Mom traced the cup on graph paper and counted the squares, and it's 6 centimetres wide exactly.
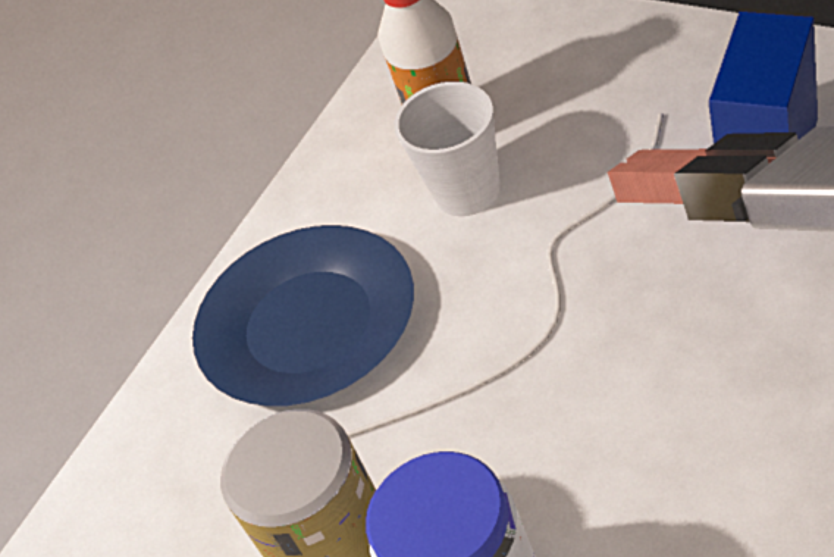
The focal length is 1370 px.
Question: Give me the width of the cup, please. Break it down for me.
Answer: Real size = 6.0 cm (given)
Answer: 6.0 cm
